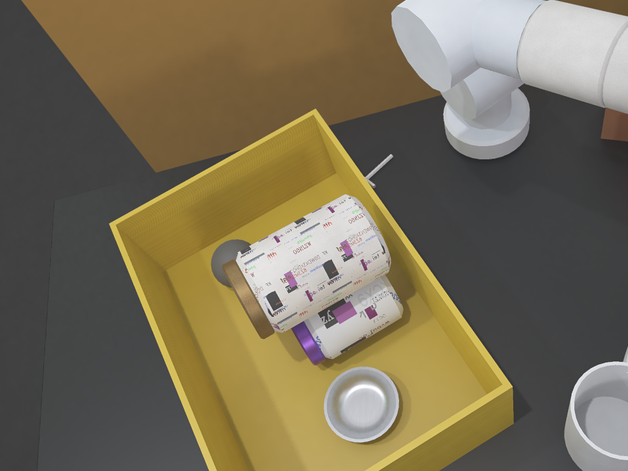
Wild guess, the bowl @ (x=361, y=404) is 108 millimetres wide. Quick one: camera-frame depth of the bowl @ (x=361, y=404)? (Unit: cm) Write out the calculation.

Real size ~ 7.8 cm
Edge pixels: (334, 431), (388, 377)
Apparent size = sqrt((388 - 334)**2 + (431 - 377)**2) = 76 px
Focal length ~ 700 px
Depth = focal length * real size / apparent size = 700 * 7.8 / 76 = 71.8 cm
